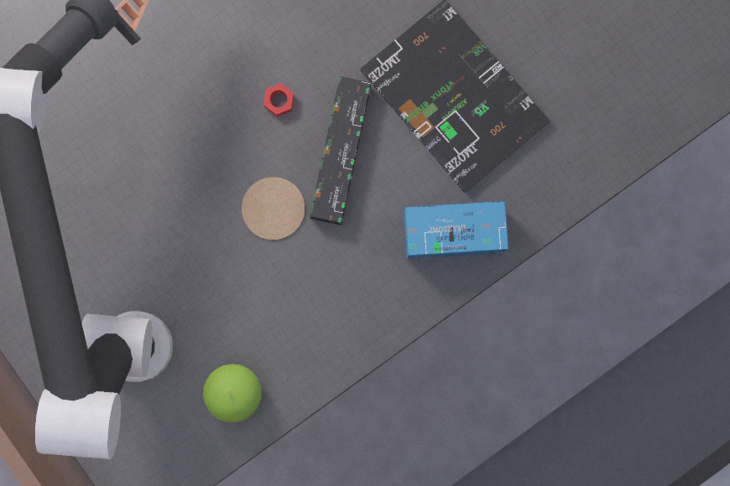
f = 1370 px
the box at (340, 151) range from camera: 1.87 m
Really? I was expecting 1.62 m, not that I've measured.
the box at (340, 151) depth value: 1.87 m
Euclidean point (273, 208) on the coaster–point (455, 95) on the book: 0.3 m
